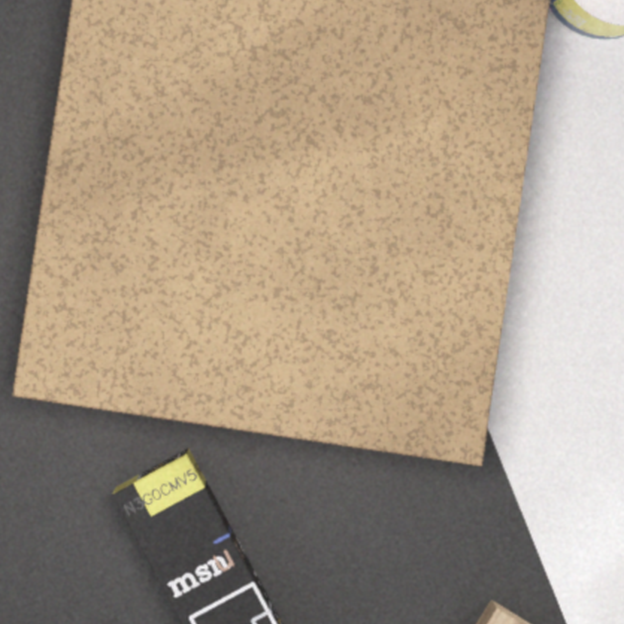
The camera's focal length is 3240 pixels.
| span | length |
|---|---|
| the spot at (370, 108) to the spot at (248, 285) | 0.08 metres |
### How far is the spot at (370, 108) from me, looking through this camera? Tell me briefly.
The distance between the lens and the spot at (370, 108) is 1.2 metres.

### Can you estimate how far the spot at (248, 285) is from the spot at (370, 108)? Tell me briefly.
Measured in 3D, the distance from the spot at (370, 108) to the spot at (248, 285) is 0.08 metres.

